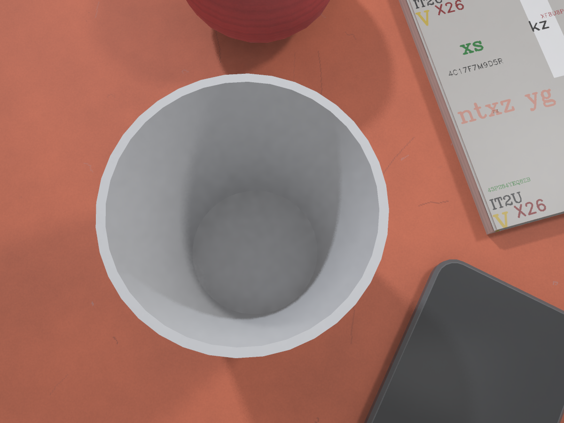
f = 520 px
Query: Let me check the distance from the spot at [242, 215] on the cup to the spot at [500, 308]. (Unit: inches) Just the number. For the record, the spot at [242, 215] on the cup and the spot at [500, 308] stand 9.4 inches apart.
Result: 9.4
